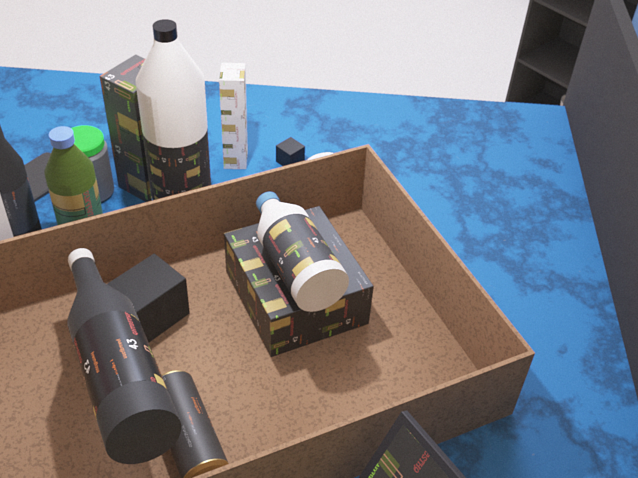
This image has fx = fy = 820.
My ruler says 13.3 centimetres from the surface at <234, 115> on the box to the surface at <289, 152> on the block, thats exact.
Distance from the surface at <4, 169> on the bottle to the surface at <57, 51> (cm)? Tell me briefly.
259.9 centimetres

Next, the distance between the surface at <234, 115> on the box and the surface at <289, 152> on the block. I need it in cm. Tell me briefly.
13.3 centimetres

